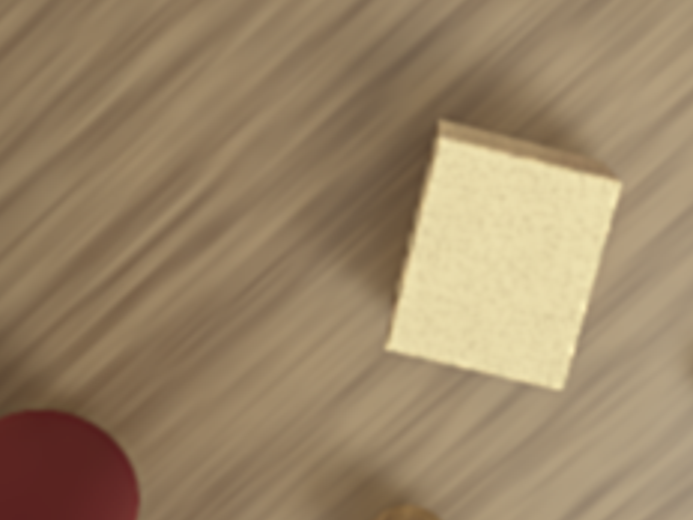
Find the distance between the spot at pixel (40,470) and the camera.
31.8 cm
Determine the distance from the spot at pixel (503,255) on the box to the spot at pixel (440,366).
6.4 cm
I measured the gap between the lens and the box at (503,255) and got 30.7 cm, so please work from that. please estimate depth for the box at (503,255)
30.7 cm
